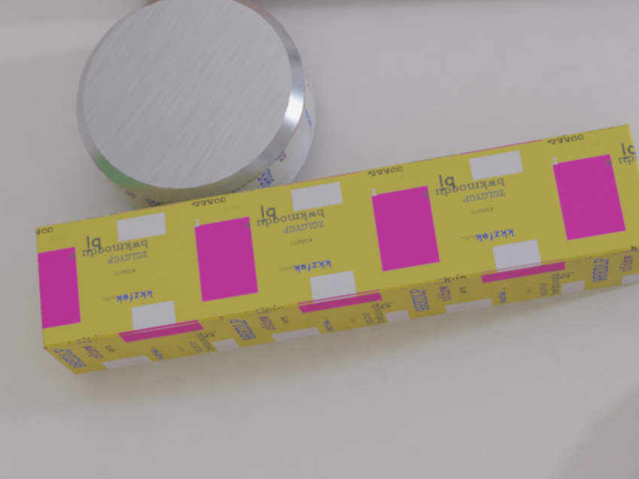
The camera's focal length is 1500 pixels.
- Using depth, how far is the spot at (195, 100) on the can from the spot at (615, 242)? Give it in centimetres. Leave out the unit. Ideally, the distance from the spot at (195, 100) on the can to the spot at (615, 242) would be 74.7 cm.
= 15.7
